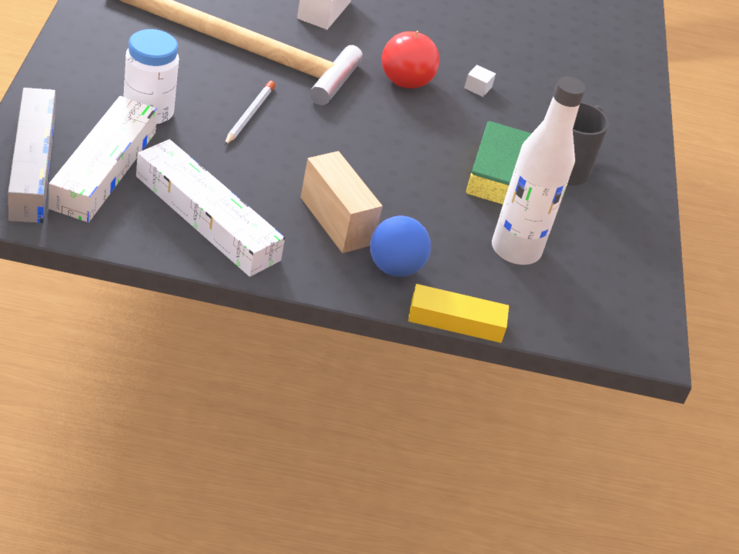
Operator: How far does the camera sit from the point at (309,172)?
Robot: The scene depth at the point at (309,172) is 1.52 metres.
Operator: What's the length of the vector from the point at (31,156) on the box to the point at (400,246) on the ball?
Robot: The vector from the point at (31,156) on the box to the point at (400,246) on the ball has a length of 0.41 metres.
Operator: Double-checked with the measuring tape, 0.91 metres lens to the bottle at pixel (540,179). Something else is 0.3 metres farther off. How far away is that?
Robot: It works out to 1.21 metres.
